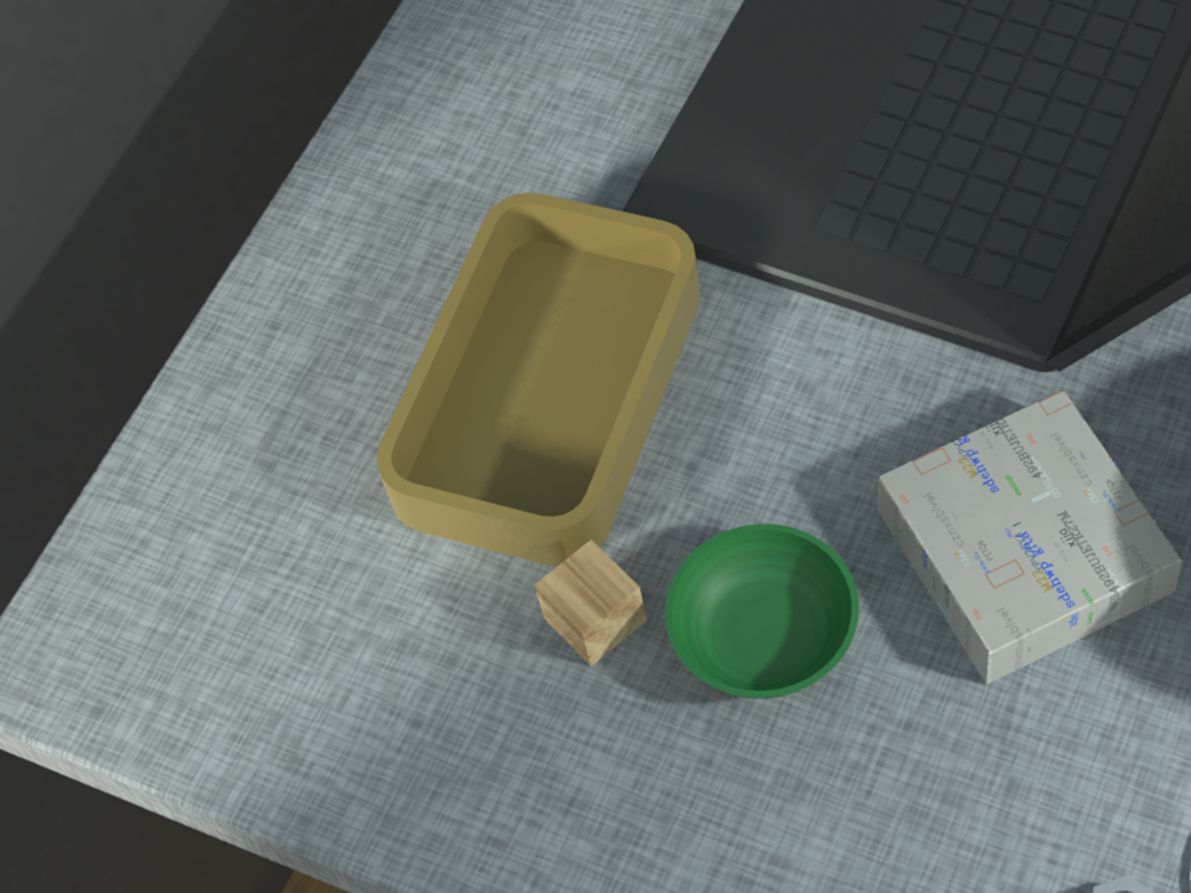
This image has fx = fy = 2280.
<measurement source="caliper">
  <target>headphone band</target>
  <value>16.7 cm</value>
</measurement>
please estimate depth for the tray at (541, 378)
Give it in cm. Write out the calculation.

True size ~ 10.6 cm
Edge pixels: (432, 332), (653, 420)
Size in the image = sqrt((653 - 432)**2 + (420 - 332)**2) = 238 px
Depth = focal length * true size / size in the image = 2280 * 10.6 / 238 = 101.5 cm
